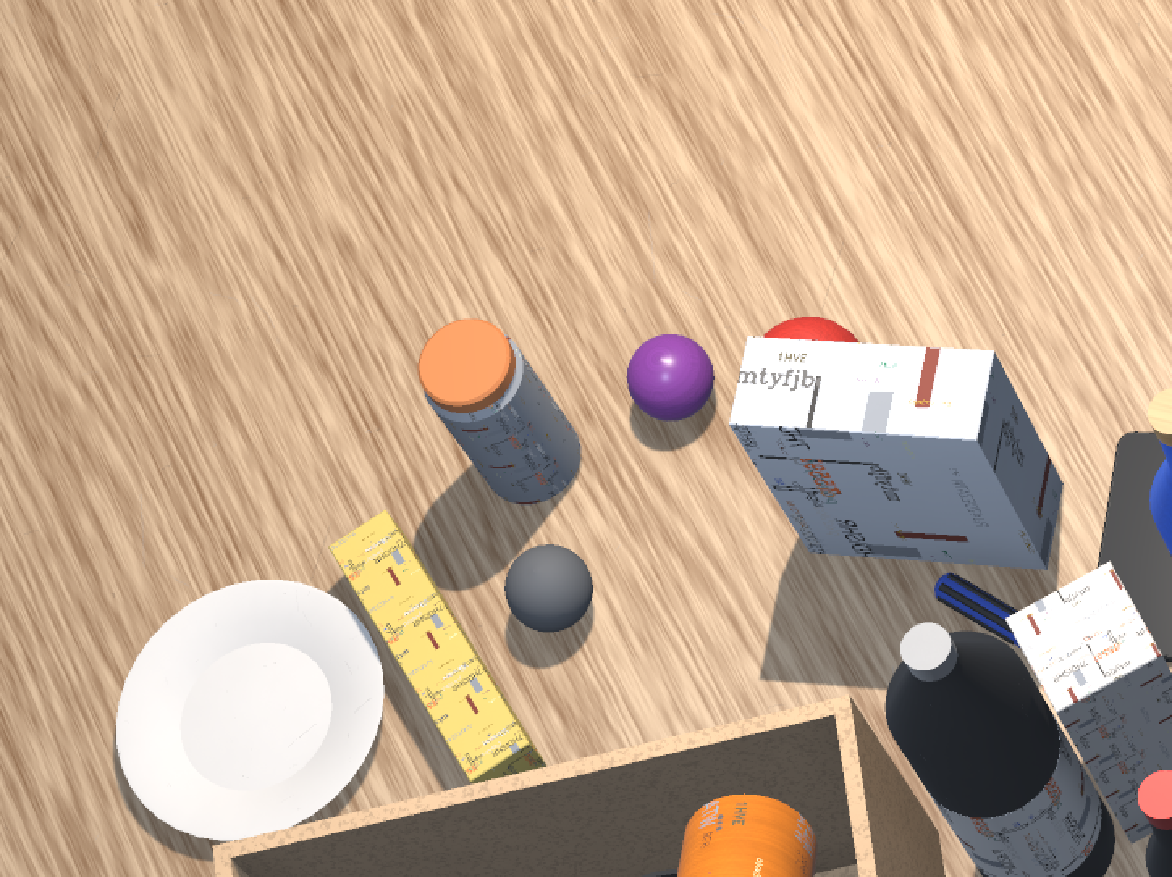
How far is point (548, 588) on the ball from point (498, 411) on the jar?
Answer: Roughly 0.12 meters in a straight line.
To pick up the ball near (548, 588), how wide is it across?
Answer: That'd be about 0.06 meters.
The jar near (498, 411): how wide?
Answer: The jar near (498, 411): about 0.06 meters.
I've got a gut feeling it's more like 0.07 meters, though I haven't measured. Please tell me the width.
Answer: Roughly 0.06 meters.
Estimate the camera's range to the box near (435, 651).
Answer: Close to 3.63 meters.
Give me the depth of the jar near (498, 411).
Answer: That's 3.58 meters.
